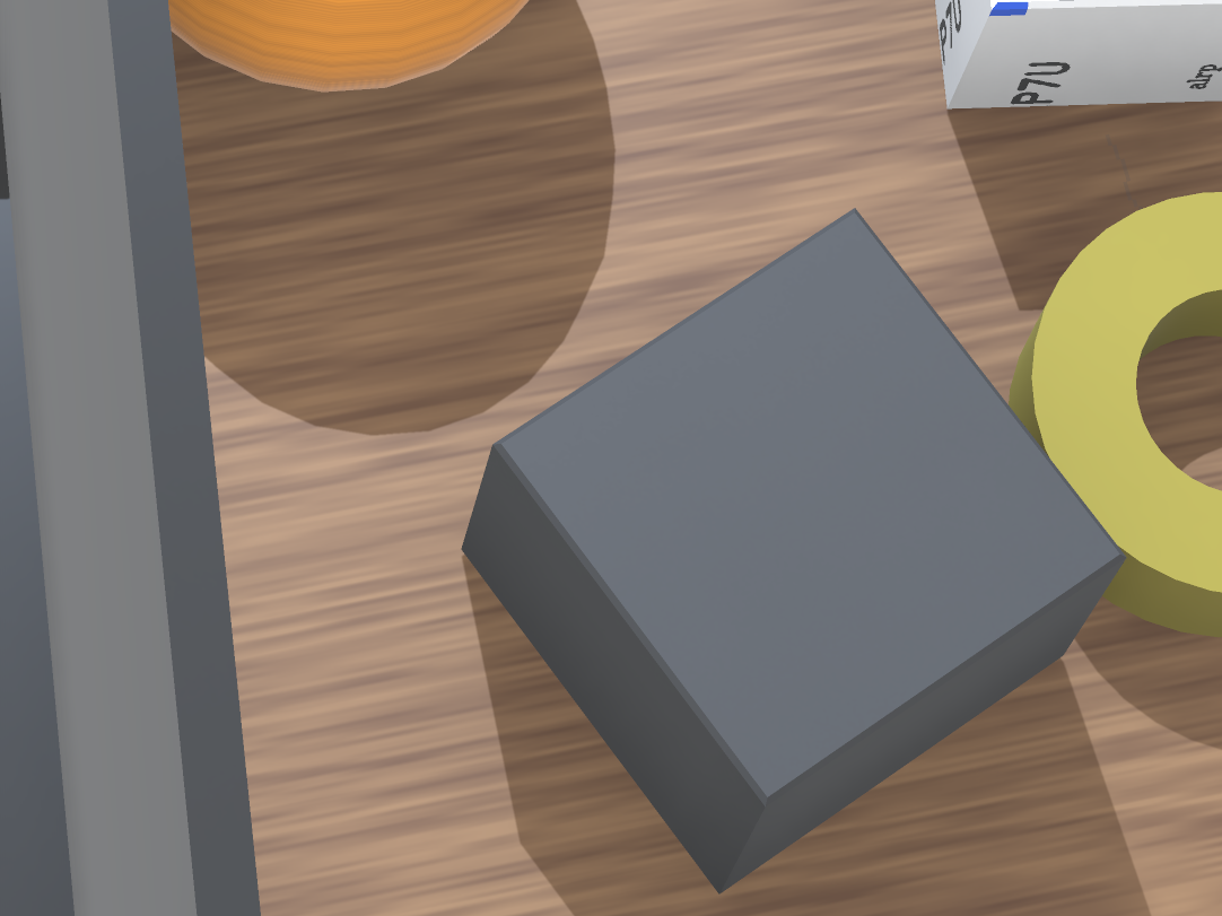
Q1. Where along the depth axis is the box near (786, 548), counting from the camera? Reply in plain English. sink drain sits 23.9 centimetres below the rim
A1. It's roughly 75.8 centimetres from the lens.

